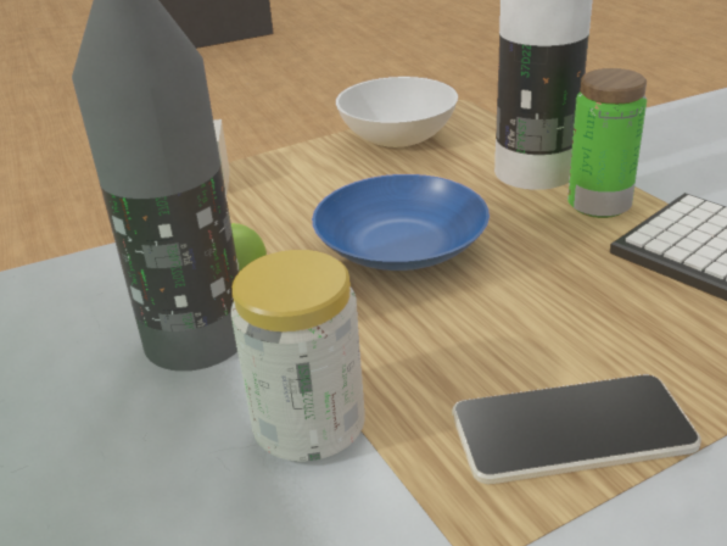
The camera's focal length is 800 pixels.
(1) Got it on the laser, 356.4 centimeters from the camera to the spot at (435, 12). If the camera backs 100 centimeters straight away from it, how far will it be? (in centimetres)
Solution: 456.4 centimeters
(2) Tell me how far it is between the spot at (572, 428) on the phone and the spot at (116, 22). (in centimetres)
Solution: 40.1 centimeters
